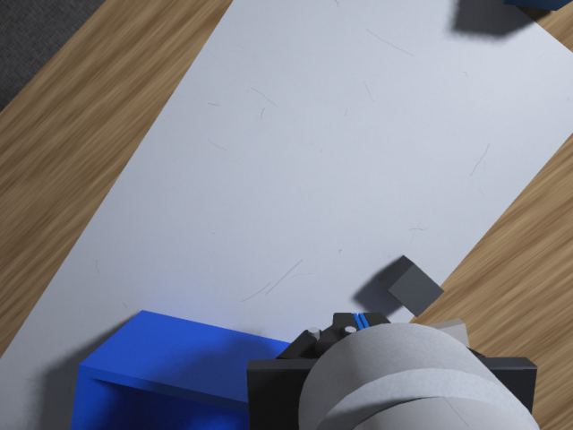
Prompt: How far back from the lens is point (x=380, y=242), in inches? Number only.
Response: 8.1

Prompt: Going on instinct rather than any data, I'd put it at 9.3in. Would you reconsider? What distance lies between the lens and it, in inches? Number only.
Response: 8.1

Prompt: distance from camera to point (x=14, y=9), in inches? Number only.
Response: 42.6

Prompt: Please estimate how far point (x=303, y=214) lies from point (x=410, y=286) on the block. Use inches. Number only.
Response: 3.1

